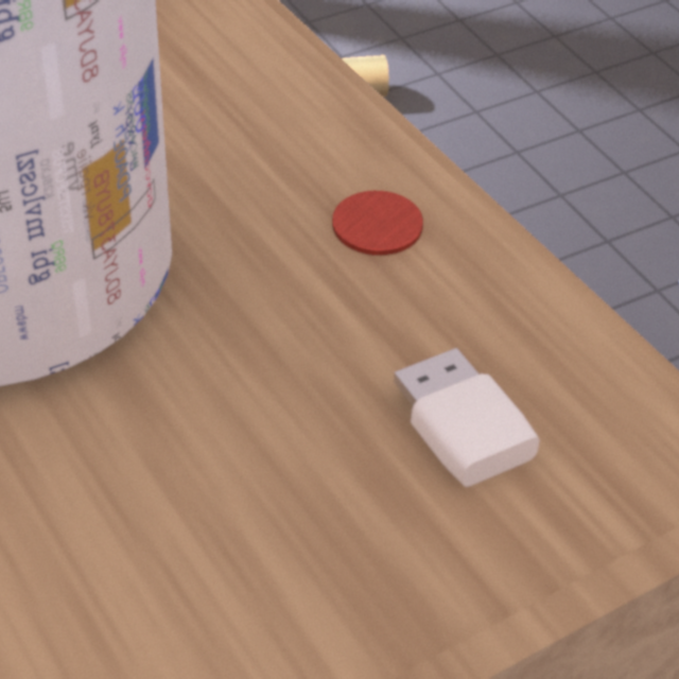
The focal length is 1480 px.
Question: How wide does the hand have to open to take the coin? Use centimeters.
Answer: Approximately 1.9 cm

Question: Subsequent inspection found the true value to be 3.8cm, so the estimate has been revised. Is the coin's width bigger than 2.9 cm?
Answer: Yes

